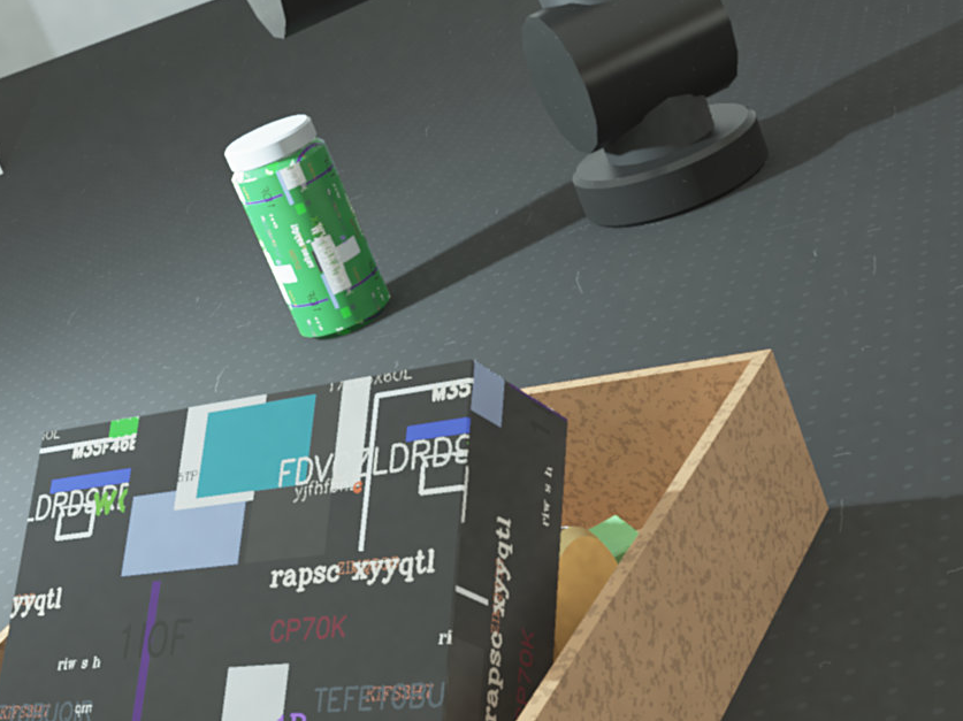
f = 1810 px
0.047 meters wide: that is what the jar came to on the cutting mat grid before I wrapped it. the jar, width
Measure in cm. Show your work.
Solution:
Real span = 4.7 cm (your figure)
Answer: 4.7 cm
